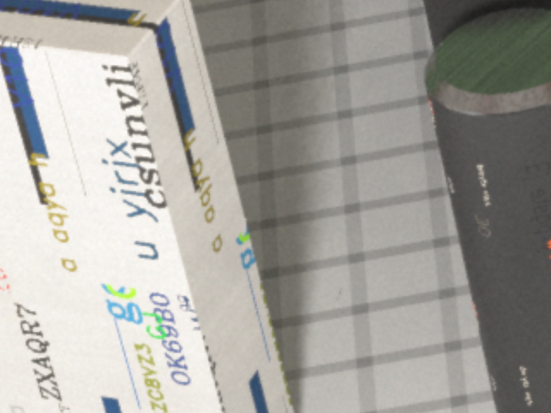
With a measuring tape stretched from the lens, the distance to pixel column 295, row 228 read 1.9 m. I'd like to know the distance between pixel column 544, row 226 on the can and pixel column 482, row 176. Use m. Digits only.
0.03
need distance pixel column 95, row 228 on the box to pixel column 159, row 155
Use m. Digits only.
0.05
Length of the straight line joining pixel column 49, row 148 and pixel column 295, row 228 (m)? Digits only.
0.26
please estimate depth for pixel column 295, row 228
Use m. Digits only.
1.9
